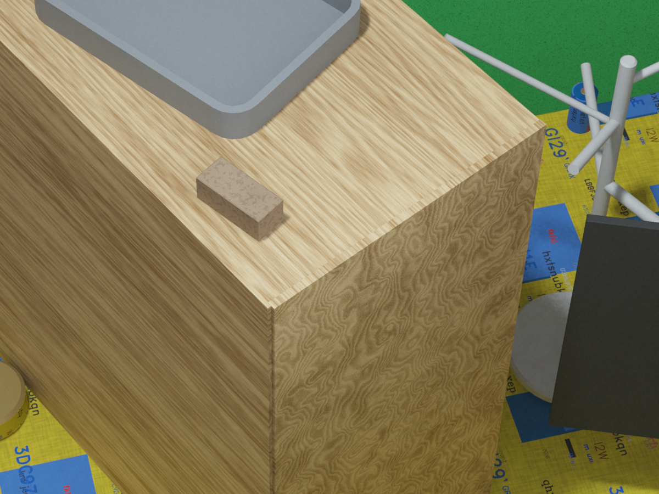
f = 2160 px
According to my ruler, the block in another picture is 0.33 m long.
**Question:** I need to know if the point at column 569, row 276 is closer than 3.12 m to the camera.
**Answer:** Yes

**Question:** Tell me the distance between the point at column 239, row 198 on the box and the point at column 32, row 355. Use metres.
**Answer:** 0.61

